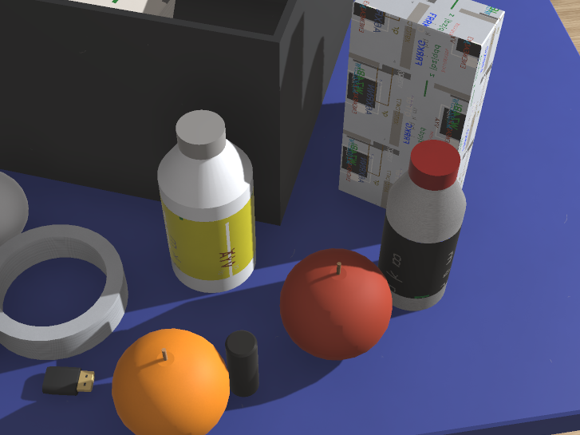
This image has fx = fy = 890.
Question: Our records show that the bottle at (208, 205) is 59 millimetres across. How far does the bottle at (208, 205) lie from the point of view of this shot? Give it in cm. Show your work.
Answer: Actual span = 5.9 cm (from the question)
Opposite edges: (161, 204), (252, 198)
Span in pixels = √((252 - 161)² + (204 - 198)²) = 91 px
Distance = focal length × actual span / span in pixels = 890 × 5.9 / 91 = 57.7 cm
